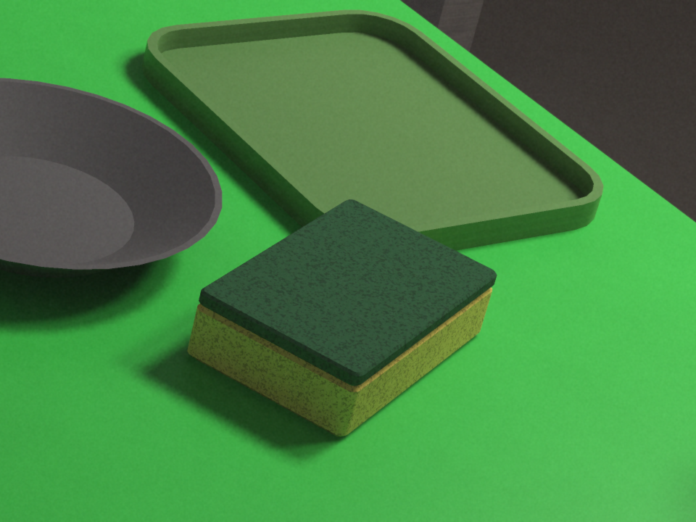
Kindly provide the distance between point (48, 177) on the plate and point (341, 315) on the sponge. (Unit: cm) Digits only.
16

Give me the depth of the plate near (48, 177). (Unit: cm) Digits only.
94.7

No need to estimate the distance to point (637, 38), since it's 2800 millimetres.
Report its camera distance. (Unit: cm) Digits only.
280

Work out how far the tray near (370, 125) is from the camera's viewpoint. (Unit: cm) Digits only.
105.7

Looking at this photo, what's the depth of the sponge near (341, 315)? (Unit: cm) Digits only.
85.8

